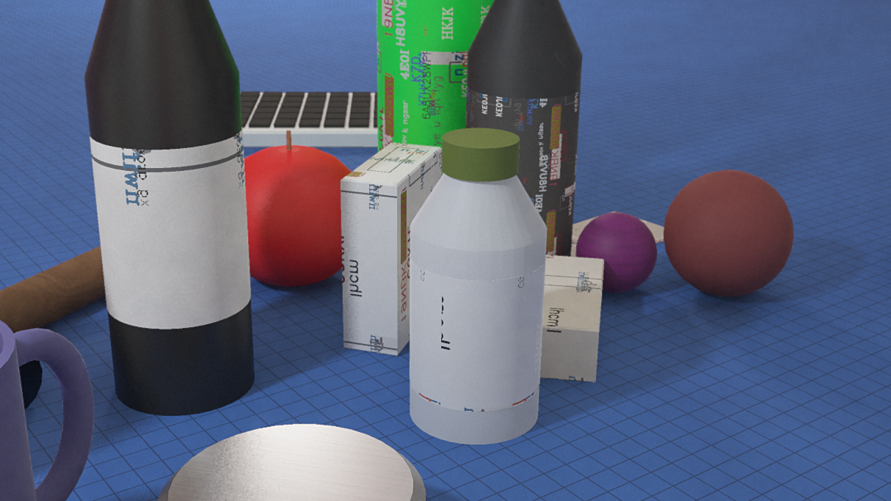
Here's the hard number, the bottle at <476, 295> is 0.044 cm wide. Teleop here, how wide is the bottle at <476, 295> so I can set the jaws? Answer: It looks closer to 5.2 cm, so I'd double-check that 0.044 cm.
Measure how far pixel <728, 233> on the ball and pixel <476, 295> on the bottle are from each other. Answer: 18.4 cm
